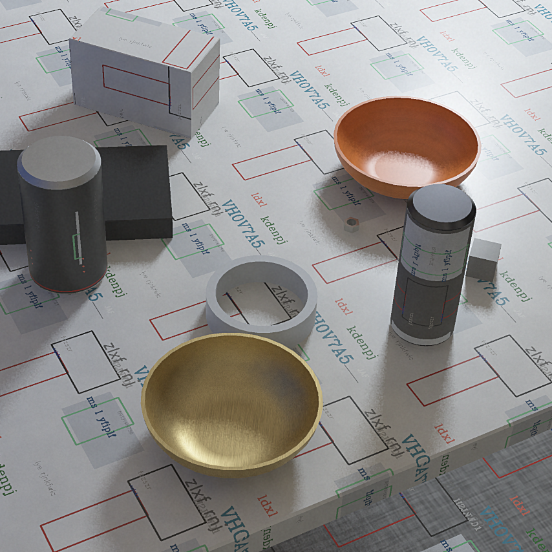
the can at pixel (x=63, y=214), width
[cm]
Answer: 6.4cm
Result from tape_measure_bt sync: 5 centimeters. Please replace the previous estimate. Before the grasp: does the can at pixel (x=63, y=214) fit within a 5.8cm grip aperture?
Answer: yes
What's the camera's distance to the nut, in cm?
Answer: 93.1cm
